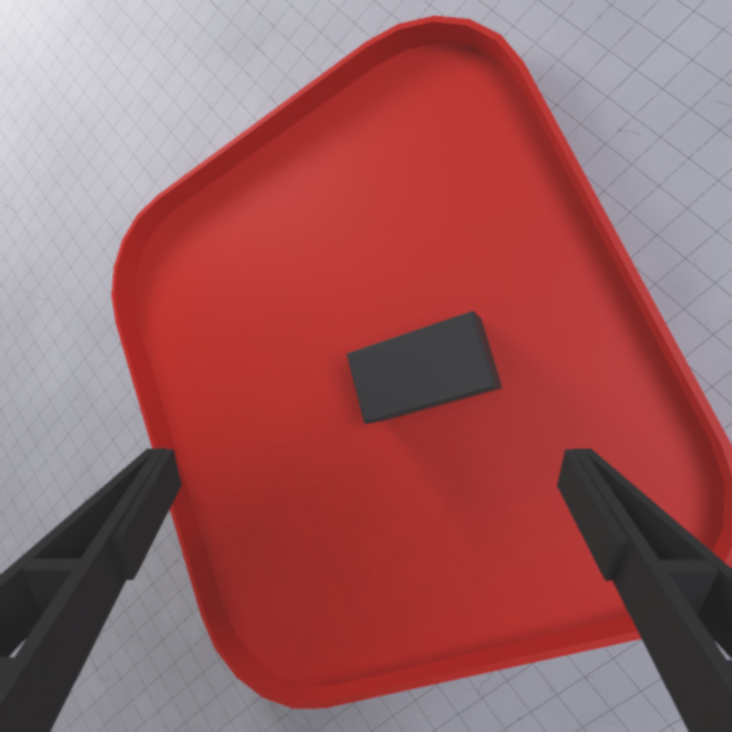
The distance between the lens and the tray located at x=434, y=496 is 9.2 inches.
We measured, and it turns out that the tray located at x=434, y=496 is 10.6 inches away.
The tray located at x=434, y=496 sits 10.6 inches from the camera.
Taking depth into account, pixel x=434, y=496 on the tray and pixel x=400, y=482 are 0.8 inches apart.
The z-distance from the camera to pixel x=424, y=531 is 10.6 inches.
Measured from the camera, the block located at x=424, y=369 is 9.6 inches away.
